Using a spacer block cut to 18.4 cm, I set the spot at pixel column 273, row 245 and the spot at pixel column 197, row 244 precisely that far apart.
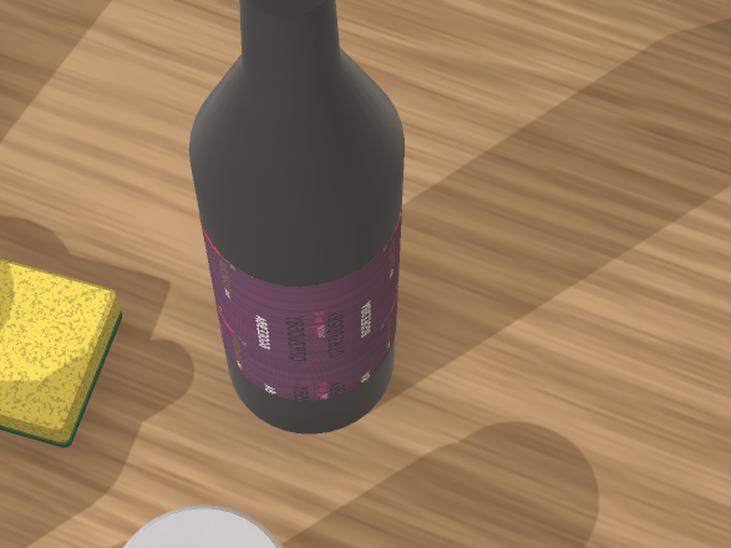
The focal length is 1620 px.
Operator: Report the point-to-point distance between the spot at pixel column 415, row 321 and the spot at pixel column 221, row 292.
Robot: I get 12.5 cm.
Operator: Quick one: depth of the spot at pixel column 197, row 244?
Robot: Depth: 67.3 cm.
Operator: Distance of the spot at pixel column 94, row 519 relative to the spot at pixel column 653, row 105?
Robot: It comes to 29.5 cm.
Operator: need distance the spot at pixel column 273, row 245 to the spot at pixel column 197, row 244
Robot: Straight line: 18.4 cm.
